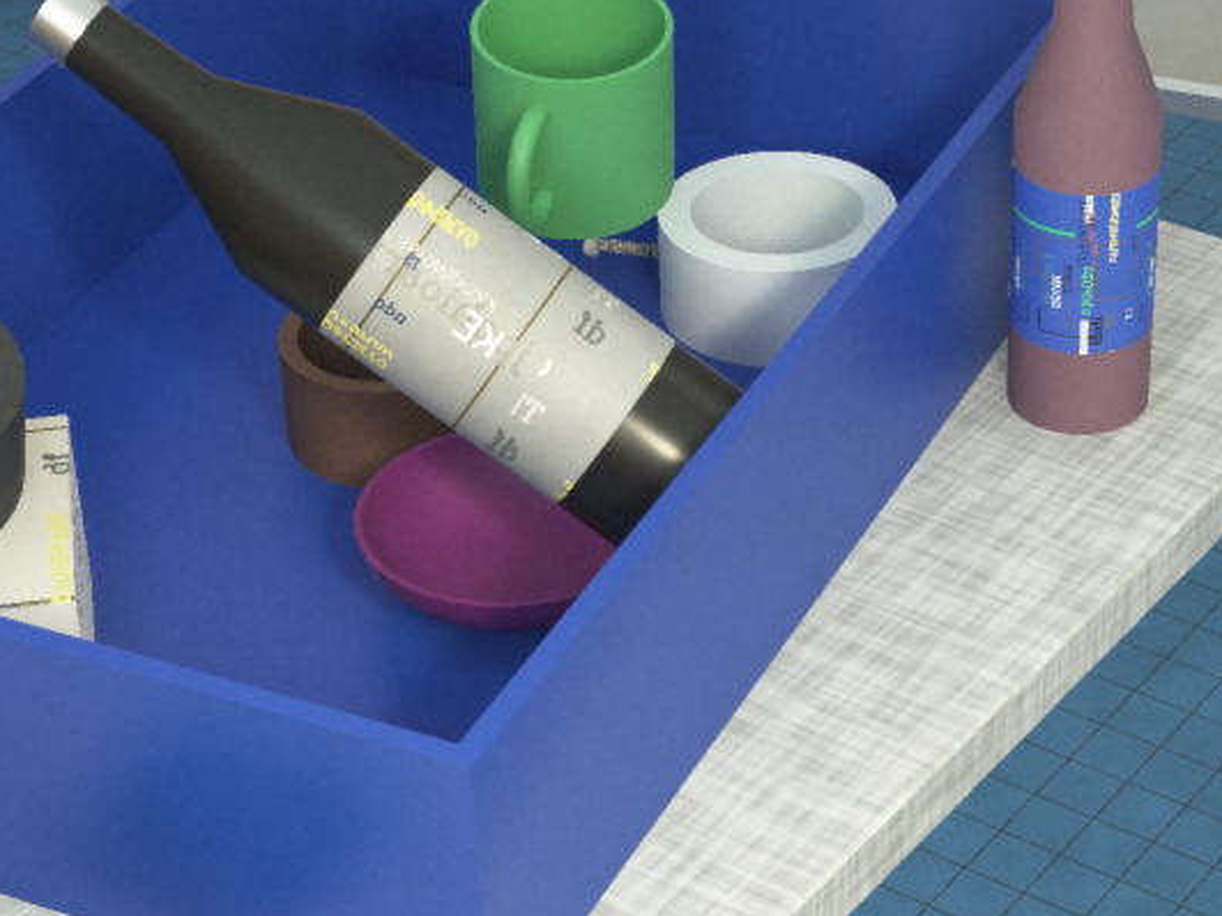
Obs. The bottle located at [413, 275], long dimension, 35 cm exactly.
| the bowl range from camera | 172 cm. |
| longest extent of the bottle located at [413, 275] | 35 cm. |
